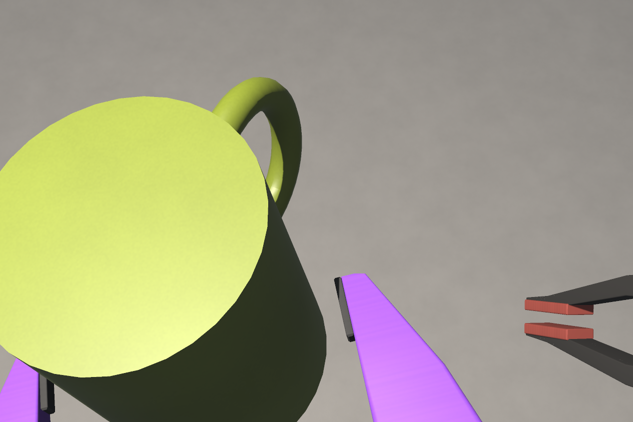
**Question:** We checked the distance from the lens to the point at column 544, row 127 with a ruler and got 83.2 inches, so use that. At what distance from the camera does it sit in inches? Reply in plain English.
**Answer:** Based on your figure, 83.2 inches.

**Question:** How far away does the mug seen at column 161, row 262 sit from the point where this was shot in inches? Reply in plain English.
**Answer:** 10.4 inches from the camera.

